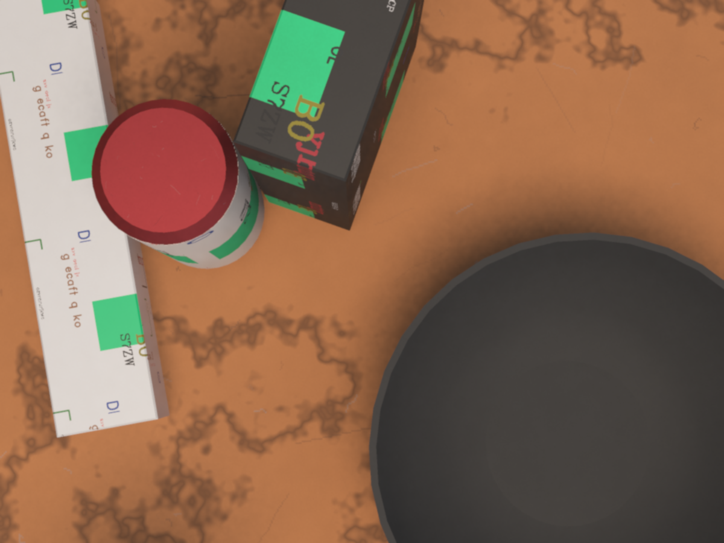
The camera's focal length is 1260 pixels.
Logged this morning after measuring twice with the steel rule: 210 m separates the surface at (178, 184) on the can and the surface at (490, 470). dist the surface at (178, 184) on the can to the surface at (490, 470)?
It looks closer to 212 mm, so I'd double-check that 210 m.
